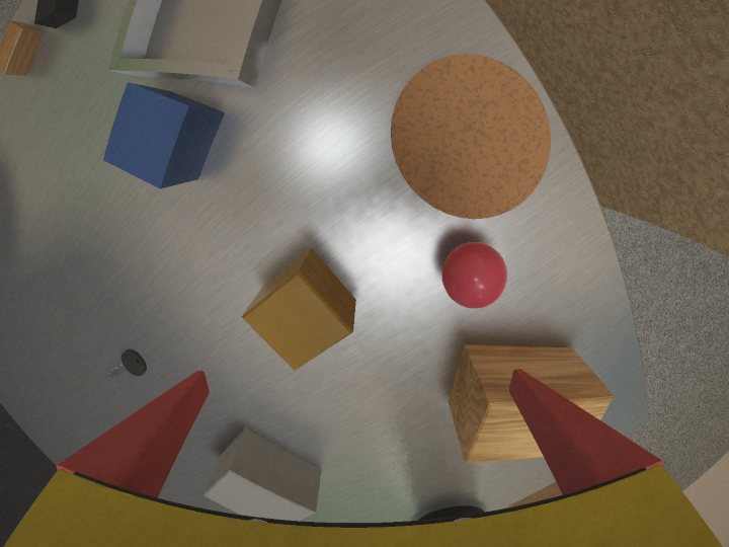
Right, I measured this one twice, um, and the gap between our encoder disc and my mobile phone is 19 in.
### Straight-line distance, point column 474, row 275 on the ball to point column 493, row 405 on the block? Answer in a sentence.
The distance is about 3 in.

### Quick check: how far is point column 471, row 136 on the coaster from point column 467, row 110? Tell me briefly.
0.6 in or so.

